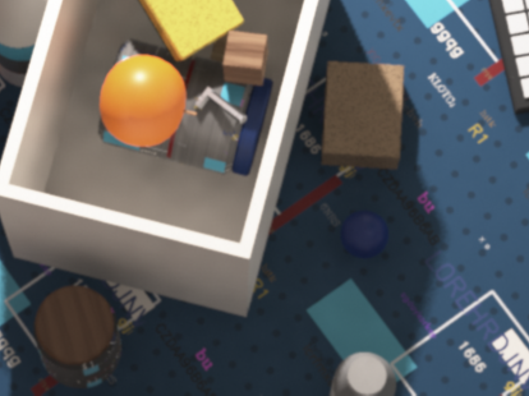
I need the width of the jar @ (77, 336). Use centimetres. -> 7 cm.
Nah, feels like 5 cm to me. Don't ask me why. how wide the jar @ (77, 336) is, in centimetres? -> 7 cm.
